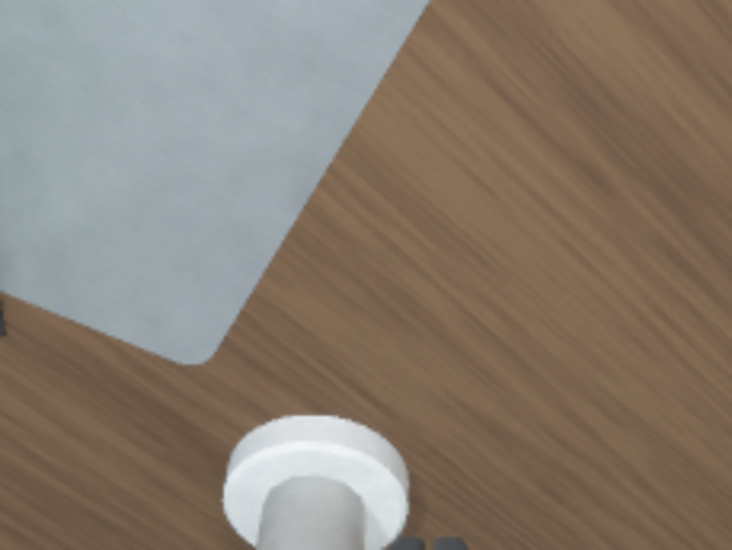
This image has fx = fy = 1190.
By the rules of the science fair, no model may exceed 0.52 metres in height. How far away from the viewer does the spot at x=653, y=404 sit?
0.553 metres.
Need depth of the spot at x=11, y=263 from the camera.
0.523 metres.
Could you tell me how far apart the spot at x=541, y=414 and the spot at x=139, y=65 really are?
0.246 metres.
